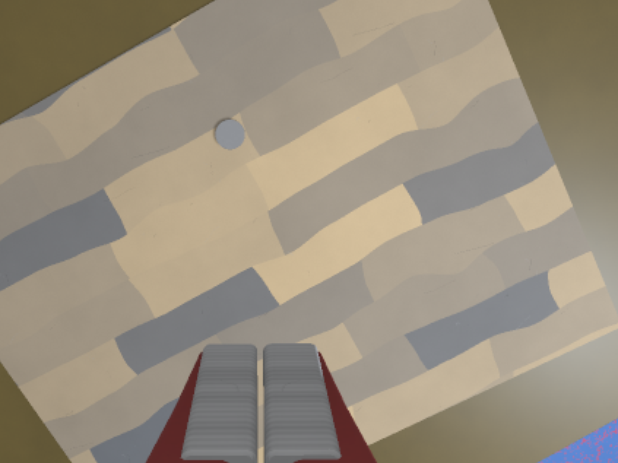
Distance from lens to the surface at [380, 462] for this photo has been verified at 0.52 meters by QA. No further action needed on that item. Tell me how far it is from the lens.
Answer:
0.52 meters
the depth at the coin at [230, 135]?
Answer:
0.44 meters
